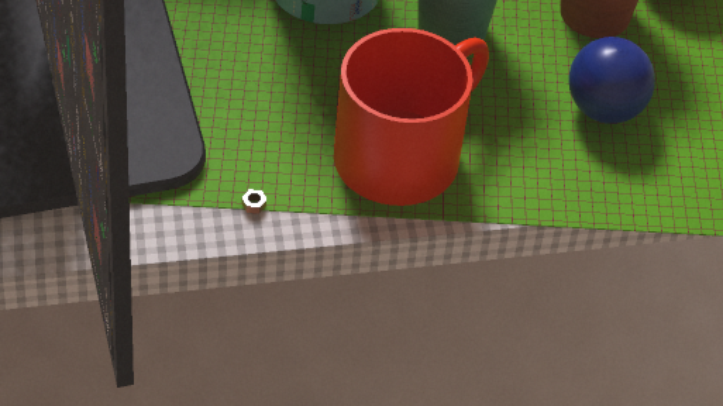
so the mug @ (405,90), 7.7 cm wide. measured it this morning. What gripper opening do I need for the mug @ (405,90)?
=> 7.7 cm
